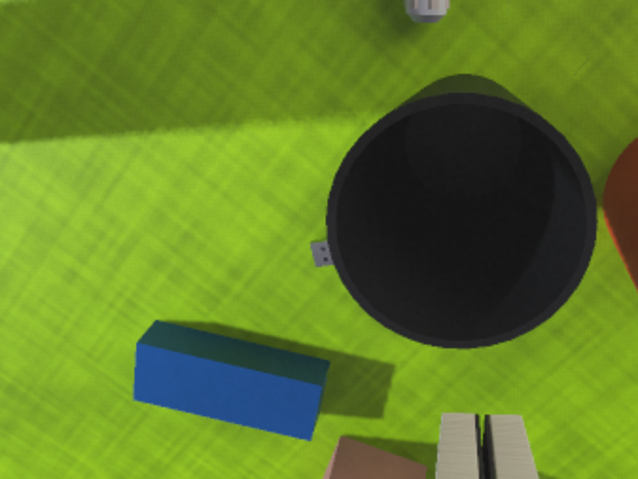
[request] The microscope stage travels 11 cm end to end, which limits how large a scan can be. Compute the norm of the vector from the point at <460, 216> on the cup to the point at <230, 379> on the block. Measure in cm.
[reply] Around 13.7 cm
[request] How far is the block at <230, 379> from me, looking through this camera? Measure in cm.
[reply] Around 35.2 cm
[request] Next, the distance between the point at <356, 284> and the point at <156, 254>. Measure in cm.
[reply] Around 16.3 cm
